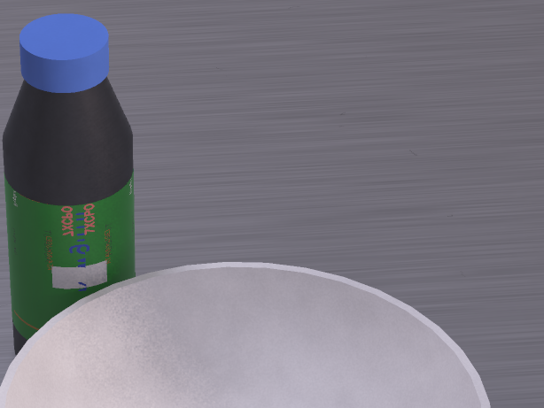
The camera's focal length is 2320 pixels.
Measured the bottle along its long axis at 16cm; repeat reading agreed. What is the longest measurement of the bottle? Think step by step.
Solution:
True size ≈ 16.0 cm (from the question)
So the length is 16.0 cm.
